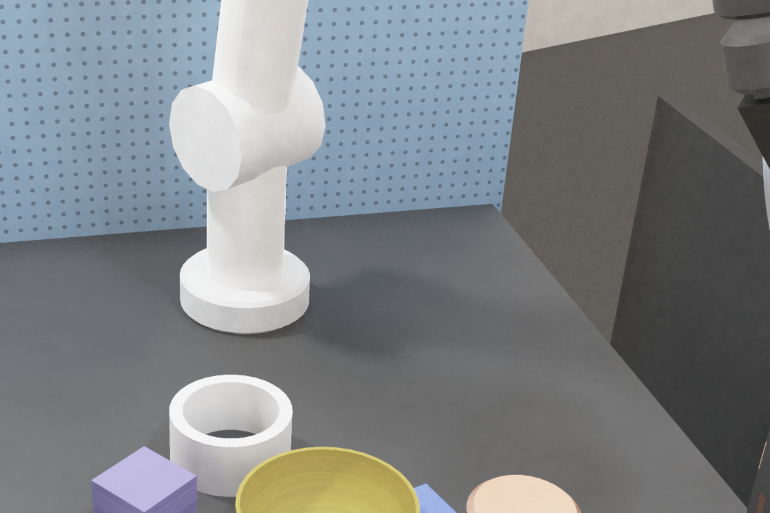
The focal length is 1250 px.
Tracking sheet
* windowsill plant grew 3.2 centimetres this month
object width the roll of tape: 9.3 centimetres
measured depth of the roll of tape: 102.9 centimetres
